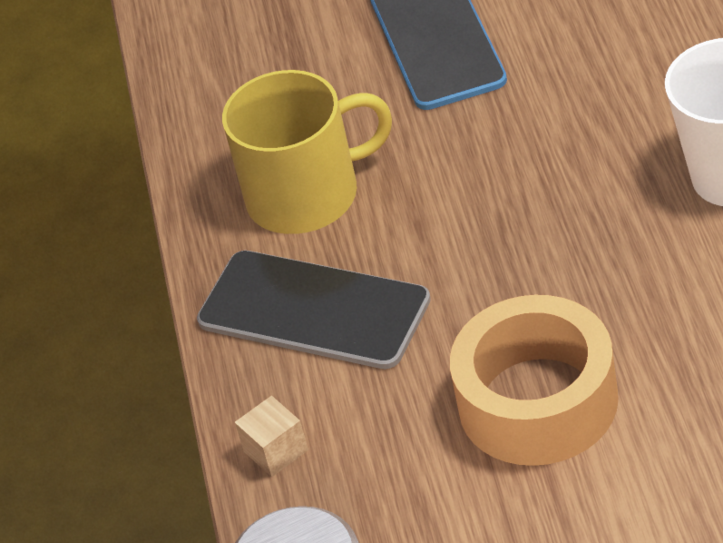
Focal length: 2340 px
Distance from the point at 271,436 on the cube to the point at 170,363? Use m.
Looks like 1.38 metres.

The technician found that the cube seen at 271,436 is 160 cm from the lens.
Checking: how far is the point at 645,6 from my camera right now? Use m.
That's 1.89 metres.

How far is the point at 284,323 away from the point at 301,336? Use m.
0.02 metres

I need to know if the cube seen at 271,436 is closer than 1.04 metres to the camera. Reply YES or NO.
NO.

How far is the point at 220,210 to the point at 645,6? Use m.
It comes to 0.39 metres.

